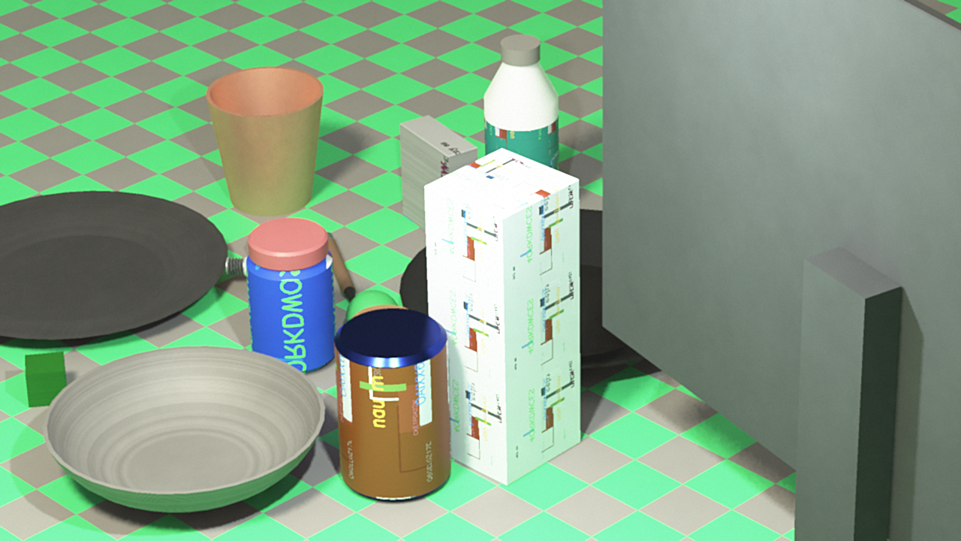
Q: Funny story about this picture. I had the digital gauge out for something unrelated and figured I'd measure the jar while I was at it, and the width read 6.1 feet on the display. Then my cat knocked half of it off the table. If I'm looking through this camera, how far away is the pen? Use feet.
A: 7.4 feet.
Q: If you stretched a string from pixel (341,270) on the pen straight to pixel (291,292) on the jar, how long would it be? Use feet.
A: 0.5 feet.
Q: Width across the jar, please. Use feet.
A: Roughly 0.2 feet. The 6.1 feet figure must have the wrong number or unit.
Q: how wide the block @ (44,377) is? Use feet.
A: 0.1 feet.
